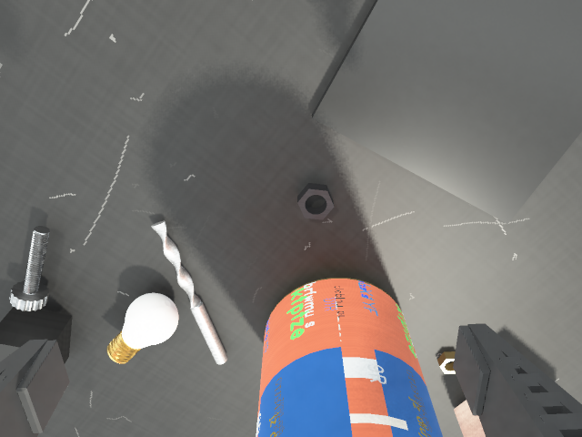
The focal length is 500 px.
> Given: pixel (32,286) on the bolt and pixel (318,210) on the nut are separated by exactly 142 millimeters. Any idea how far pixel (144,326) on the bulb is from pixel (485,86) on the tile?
Straight line: 186 millimeters.
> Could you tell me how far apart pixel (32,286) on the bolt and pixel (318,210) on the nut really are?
Based on your figure, 142 millimeters.
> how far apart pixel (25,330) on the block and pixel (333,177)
167 millimeters
